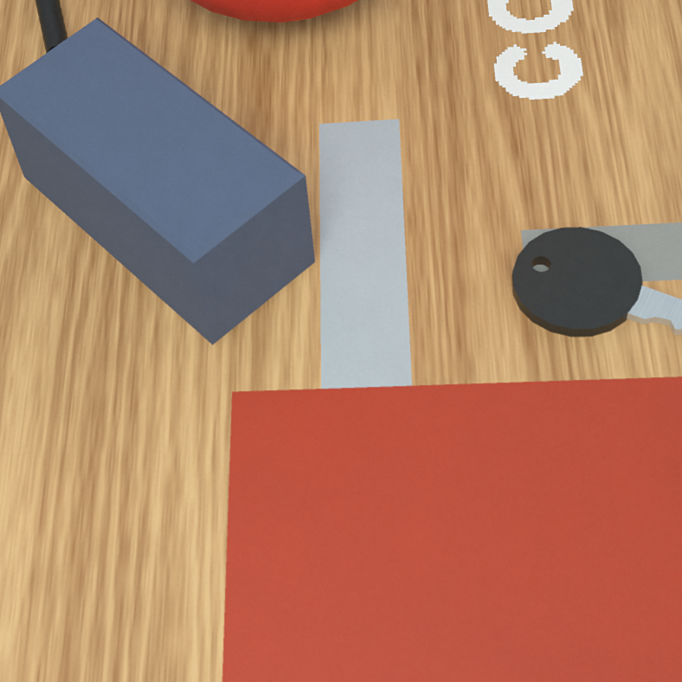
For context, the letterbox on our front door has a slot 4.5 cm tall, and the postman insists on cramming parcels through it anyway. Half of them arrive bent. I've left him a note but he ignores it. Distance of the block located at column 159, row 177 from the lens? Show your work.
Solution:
Actual size ≈ 7.4 cm
Opposite edges: (35, 61), (286, 284)
Size in the image = √((286 − 35)² + (284 − 61)²) = 336 px
Focal length ≈ 1390 px
Distance from the camera = focal length × actual size ÷ size in the image = 1390 × 7.4 ÷ 336 = 30.6 cm
